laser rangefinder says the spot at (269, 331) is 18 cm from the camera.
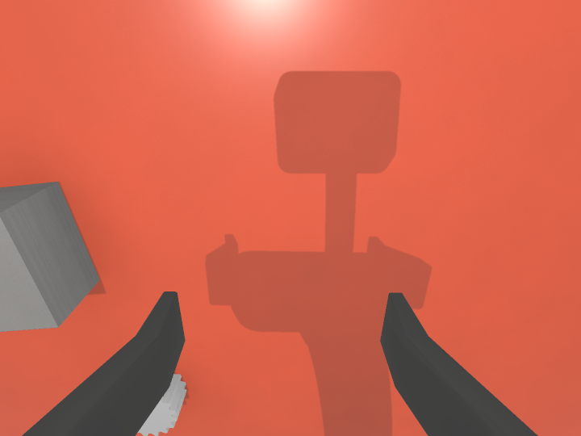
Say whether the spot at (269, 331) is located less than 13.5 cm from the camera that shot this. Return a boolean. false
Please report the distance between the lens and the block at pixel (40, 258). 13.2 cm
